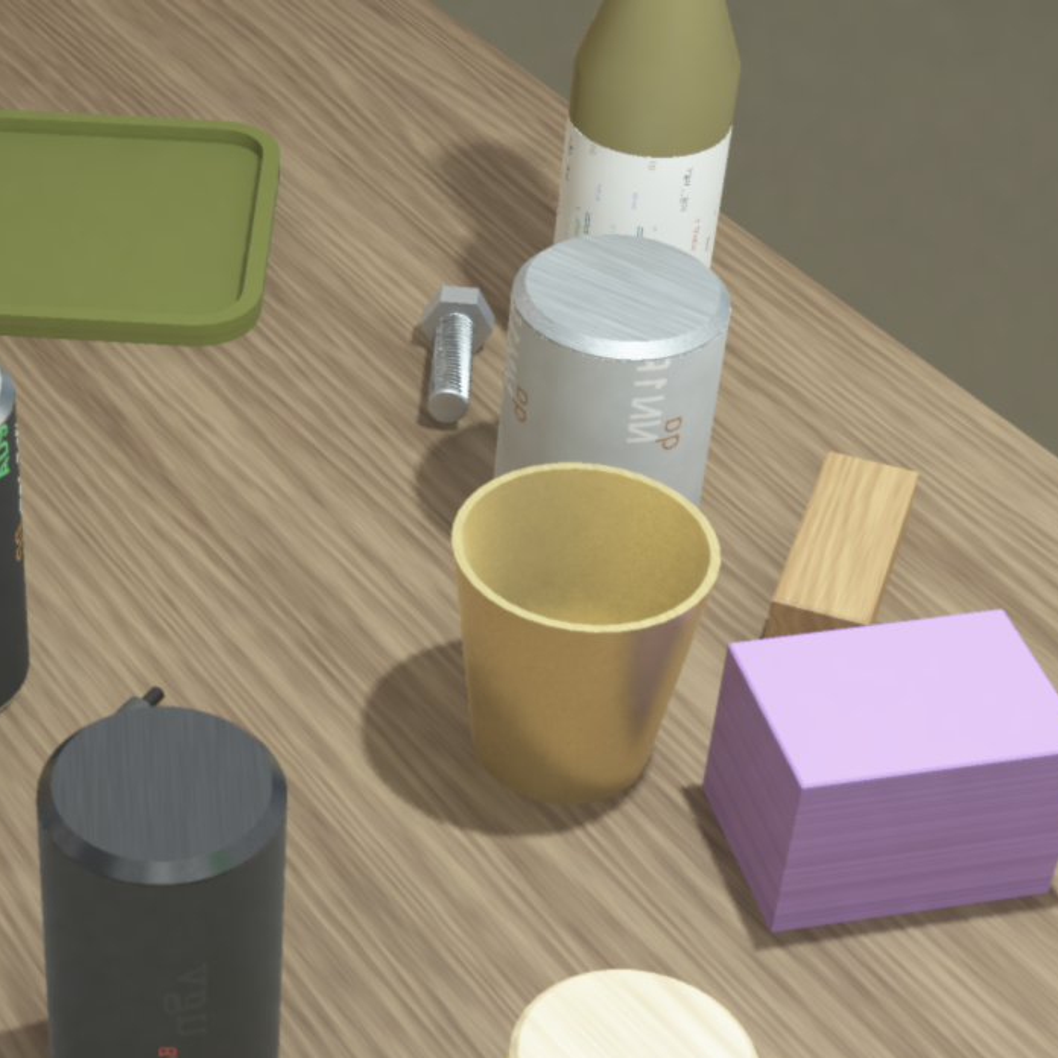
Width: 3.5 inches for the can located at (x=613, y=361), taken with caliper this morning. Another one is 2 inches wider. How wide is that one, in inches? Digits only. 5.5
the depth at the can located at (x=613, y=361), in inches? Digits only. 41.3
